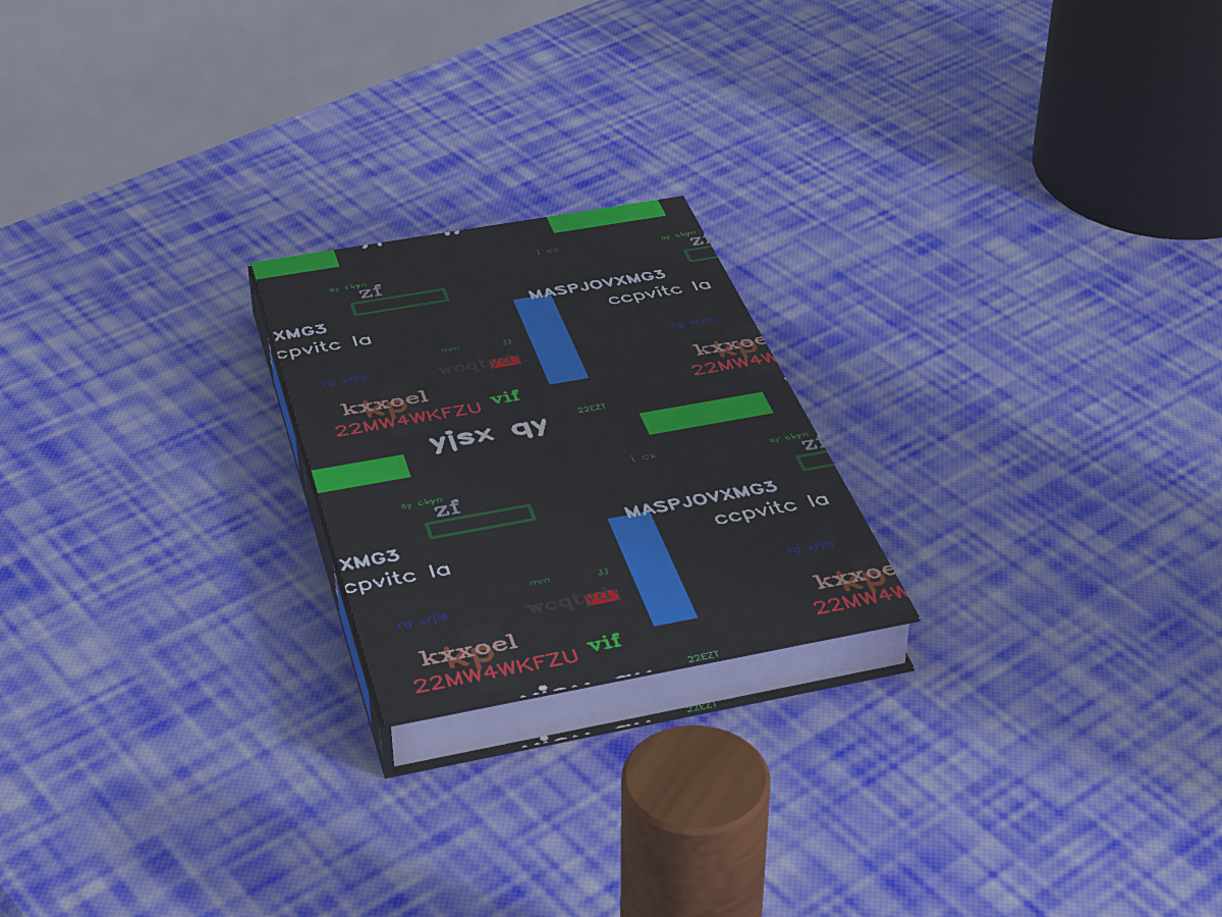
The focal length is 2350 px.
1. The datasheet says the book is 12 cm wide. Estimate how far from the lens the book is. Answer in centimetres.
54.2 cm
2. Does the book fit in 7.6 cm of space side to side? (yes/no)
no
